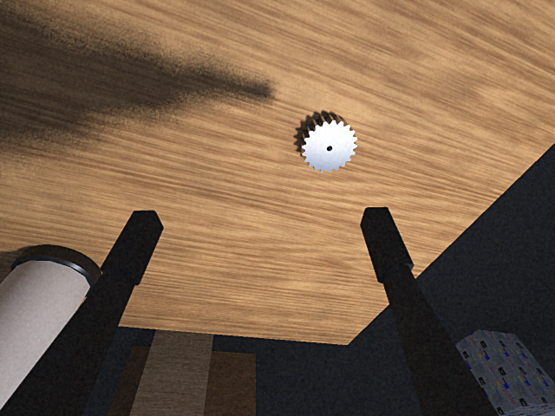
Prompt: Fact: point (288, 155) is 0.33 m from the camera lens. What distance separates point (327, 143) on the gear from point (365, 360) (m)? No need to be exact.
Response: around 3.19 m

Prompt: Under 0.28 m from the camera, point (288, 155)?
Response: no

